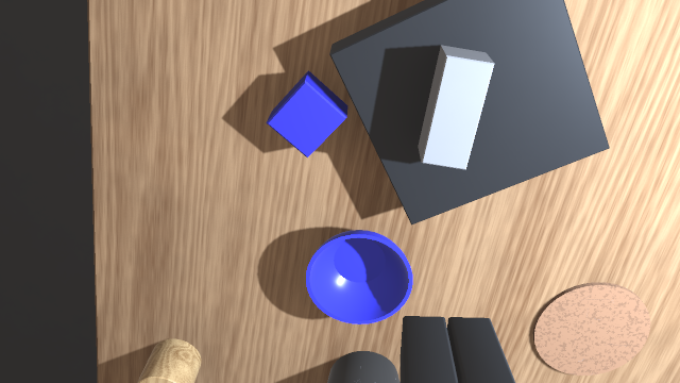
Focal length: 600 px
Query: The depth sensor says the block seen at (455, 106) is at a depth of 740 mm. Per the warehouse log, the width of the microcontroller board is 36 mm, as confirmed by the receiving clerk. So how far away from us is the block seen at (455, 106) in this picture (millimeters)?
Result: 740 mm
